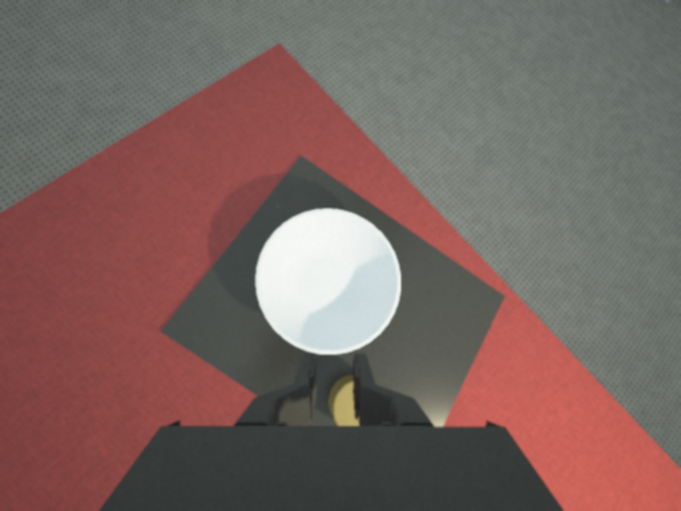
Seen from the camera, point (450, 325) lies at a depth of 39.2 cm.
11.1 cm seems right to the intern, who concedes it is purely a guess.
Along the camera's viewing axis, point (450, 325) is 39.2 cm out.
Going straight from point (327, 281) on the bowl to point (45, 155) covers 144.1 cm.
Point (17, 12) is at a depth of 130 cm.
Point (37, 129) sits 121.9 cm from the camera.
